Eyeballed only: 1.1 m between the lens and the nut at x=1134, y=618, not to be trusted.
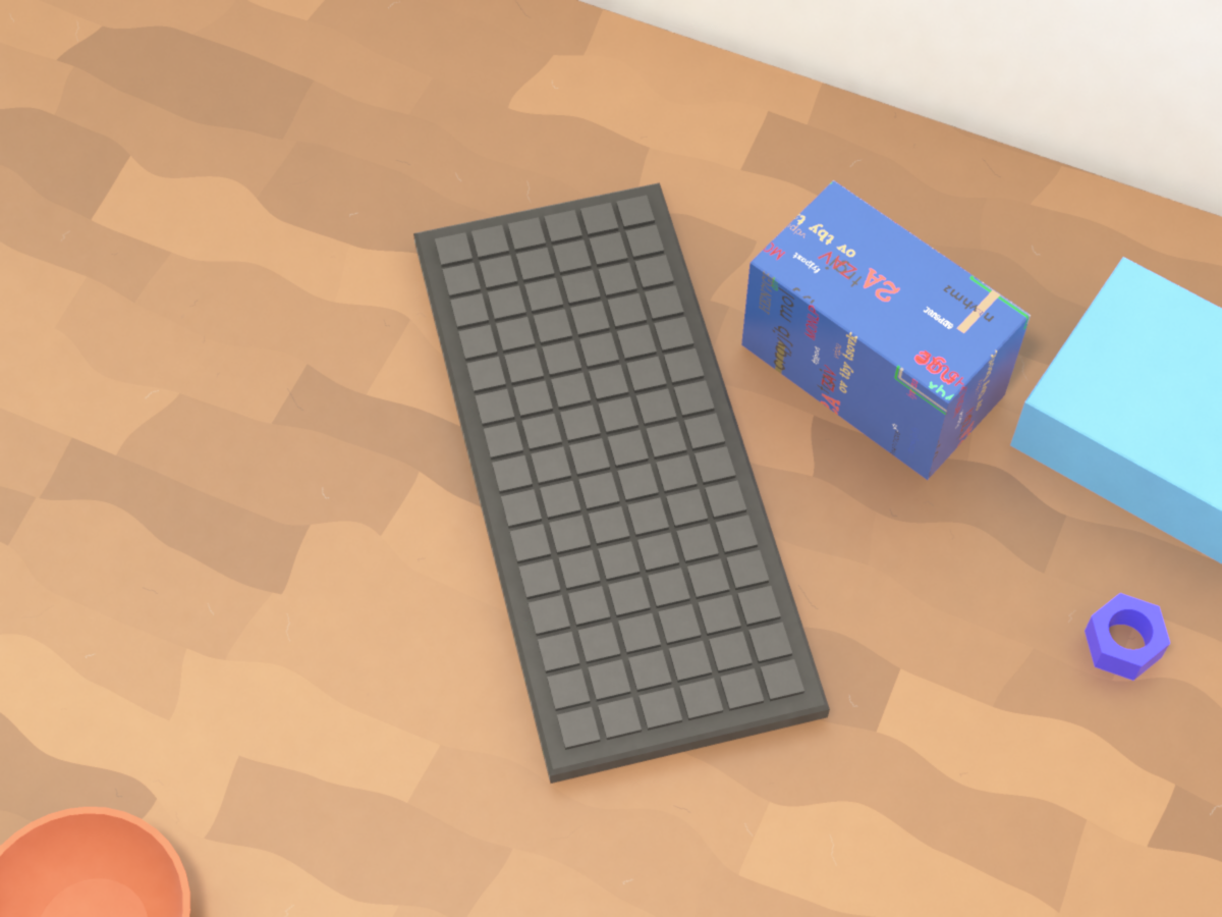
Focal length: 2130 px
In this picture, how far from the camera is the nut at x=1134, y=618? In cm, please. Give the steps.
Actual size ≈ 3.6 cm
Endpoints: (1089, 623), (1165, 650)
Size in the image = √((1165 - 1089)² + (650 - 623)²) = 81 px
Distance from the camera = focal length · actual size / size in the image = 2130 · 3.6 / 81 = 94.7 cm
